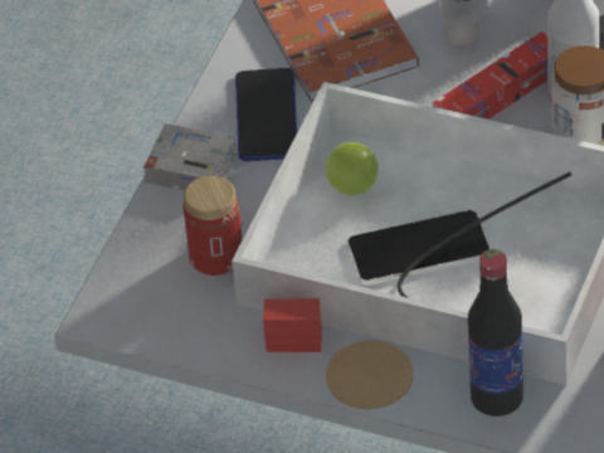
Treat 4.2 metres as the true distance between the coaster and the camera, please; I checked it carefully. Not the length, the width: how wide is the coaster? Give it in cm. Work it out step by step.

Distance from the camera = 420.0 cm (given)
Edges: (326, 374), (412, 374)
Apparent span = 412 - 326 = 86 px
Focal length ≈ 3700 px
Actual span = distance from the camera × apparent span / focal length = 420.0 × 86 / 3700 = 9.8 cm
